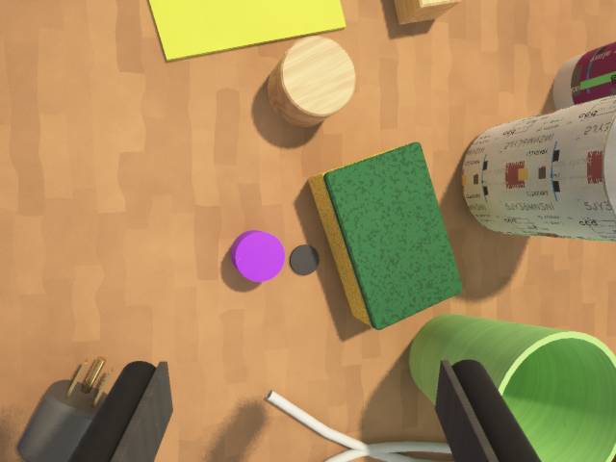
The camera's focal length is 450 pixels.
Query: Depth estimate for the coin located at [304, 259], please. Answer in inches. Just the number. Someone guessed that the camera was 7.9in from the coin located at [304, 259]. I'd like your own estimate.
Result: 10.6
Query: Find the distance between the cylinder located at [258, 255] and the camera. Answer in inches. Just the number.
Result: 9.5
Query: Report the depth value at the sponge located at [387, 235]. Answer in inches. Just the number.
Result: 9.8
